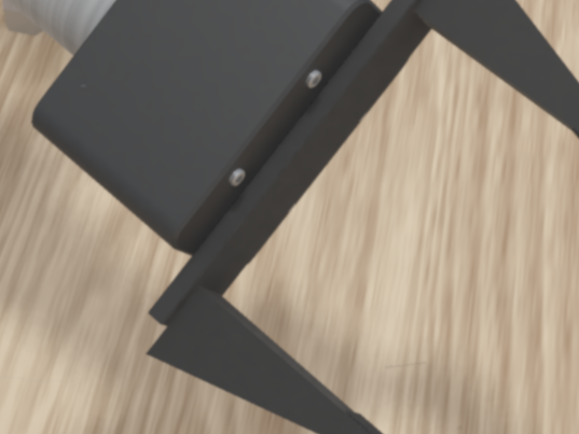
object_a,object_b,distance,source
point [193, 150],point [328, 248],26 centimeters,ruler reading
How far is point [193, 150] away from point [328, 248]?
26 centimeters.
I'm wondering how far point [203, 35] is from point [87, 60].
3.6 centimeters.
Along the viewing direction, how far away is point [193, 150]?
48.6 centimeters.
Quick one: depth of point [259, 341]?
49.4 centimeters.
